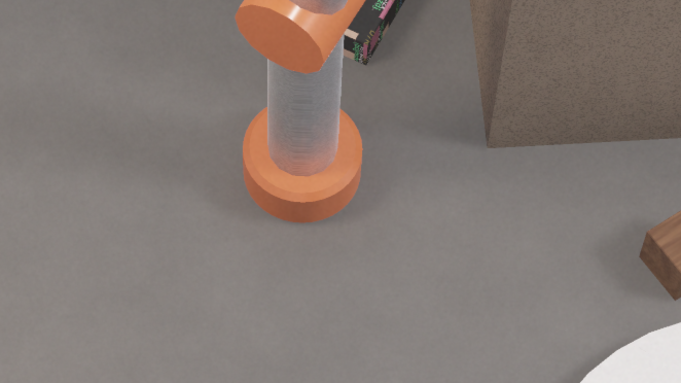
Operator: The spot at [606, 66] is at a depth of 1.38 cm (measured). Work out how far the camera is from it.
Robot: It looks closer to 1.38 meters, so I'd double-check that 1.38 cm.
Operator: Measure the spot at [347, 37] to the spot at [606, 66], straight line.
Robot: 0.17 meters.
